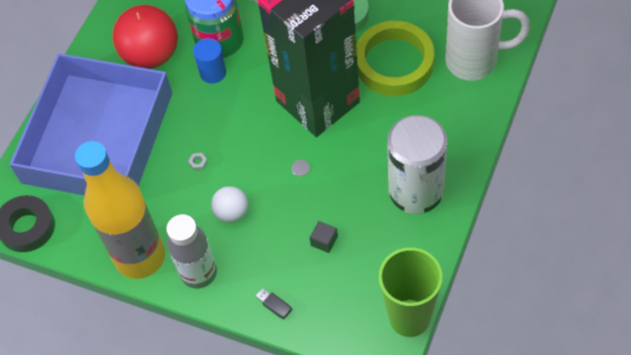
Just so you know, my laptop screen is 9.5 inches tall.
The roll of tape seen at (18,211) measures 2.6 inches across.
